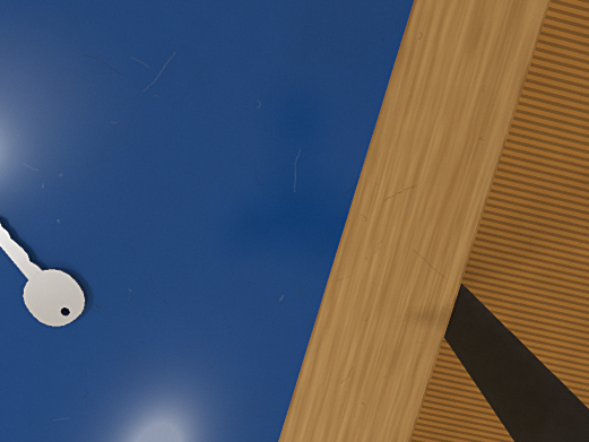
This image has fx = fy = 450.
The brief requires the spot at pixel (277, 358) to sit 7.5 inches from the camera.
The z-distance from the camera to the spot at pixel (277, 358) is 8.2 inches.
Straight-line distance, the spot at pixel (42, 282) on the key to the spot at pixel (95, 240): 1.2 inches.
